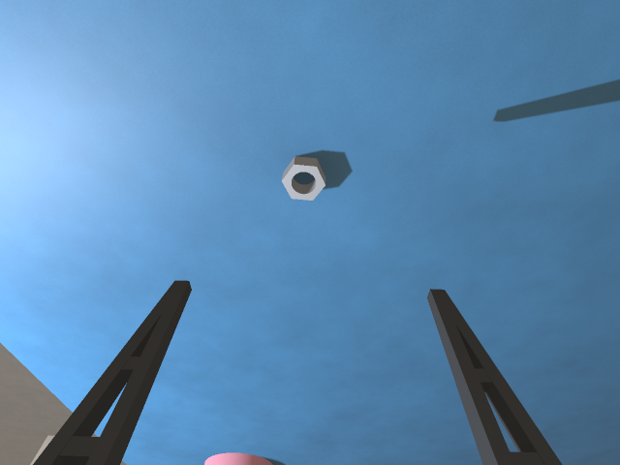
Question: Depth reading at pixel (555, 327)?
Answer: Pixel (555, 327) has a depth from the camera of 241 millimeters.

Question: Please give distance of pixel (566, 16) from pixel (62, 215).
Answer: In the real scene, pixel (566, 16) and pixel (62, 215) are separated by 264 millimeters, point to point.

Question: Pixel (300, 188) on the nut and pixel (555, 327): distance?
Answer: Between pixel (300, 188) on the nut and pixel (555, 327), the distance is 224 millimeters.

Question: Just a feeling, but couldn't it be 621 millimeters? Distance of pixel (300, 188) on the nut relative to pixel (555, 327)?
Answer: From pixel (300, 188) on the nut to pixel (555, 327) it is 224 millimeters.

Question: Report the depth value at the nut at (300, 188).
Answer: The distance from the camera to the nut at (300, 188) is 169 millimeters.

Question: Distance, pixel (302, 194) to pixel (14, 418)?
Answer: Measured point to point, pixel (302, 194) and pixel (14, 418) are 2448 millimeters apart.

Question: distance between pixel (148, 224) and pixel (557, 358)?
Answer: Pixel (148, 224) and pixel (557, 358) are 327 millimeters apart.

